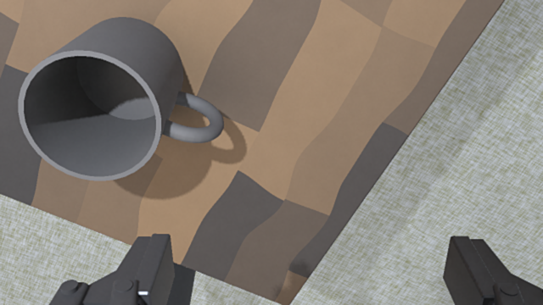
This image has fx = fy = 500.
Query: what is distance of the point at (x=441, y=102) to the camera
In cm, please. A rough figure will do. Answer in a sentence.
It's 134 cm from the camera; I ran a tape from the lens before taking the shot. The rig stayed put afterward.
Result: You said it's 134 cm.
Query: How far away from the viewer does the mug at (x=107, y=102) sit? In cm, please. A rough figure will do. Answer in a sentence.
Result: That's 38 cm.
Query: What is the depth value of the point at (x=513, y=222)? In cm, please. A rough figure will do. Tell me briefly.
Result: 152 cm.
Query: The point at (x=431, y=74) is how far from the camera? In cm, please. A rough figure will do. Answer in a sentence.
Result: It's 38 cm away.
